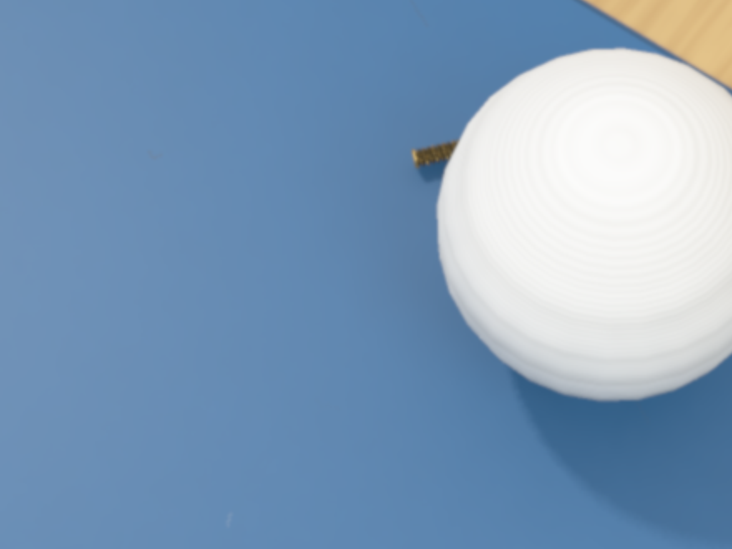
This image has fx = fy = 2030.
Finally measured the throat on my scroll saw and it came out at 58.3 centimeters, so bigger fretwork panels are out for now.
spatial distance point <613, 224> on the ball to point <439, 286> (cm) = 4.8
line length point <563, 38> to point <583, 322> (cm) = 6.7
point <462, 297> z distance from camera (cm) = 24.6
